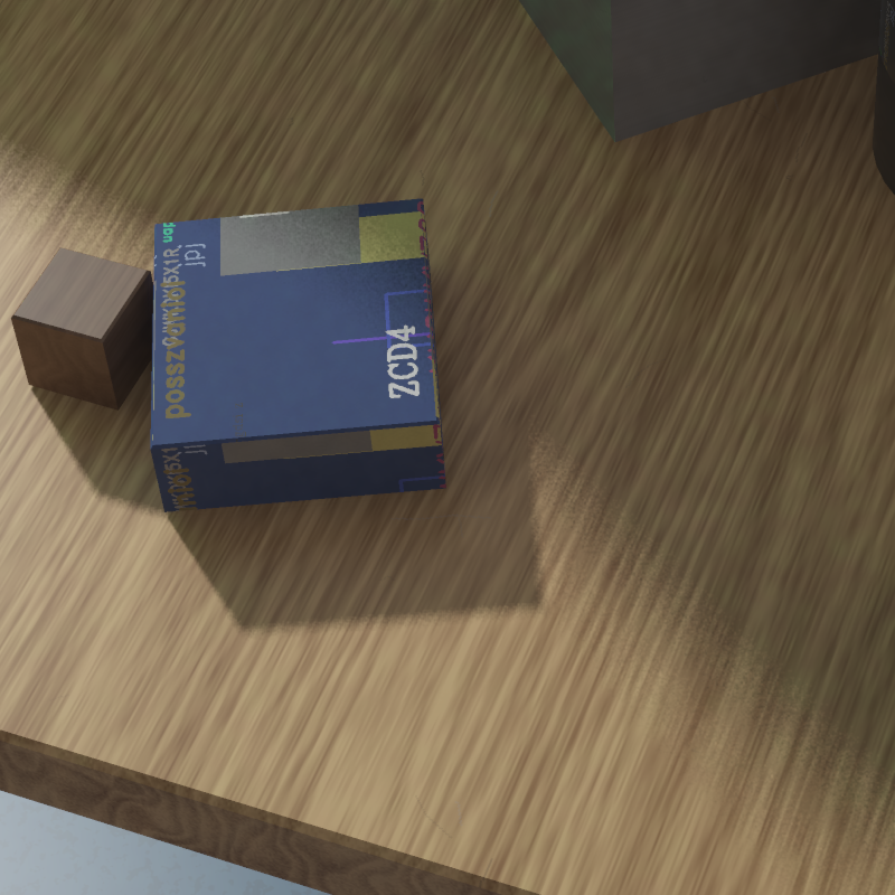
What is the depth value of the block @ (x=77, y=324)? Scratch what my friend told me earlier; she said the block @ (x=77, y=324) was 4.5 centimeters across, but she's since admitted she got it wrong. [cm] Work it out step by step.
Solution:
Actual size ≈ 4.1 cm
Endpoints: (17, 307), (151, 345)
Size in pixels = √((151 − 17)² + (345 − 307)²) = 139 px
Focal length ≈ 2750 px
Depth = focal length × actual size ÷ size in pixels = 2750 × 4.1 ÷ 139 = 81.1 cm
